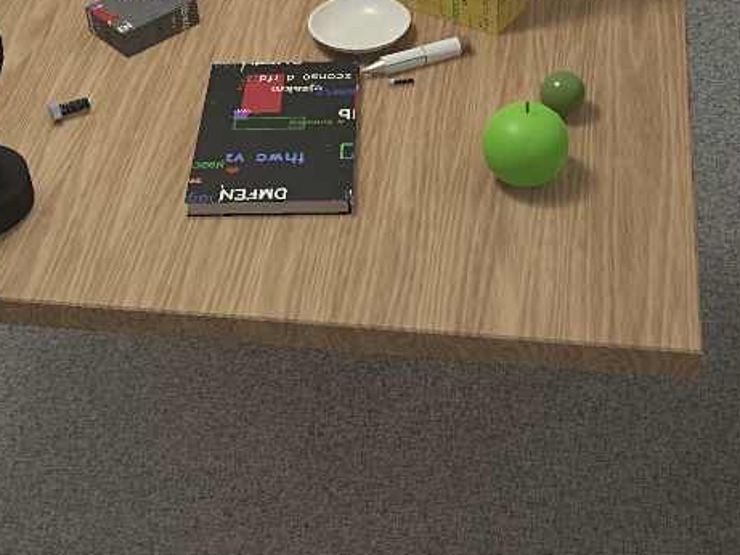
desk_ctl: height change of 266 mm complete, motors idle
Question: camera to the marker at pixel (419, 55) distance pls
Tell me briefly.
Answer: Looks like 1251 mm.

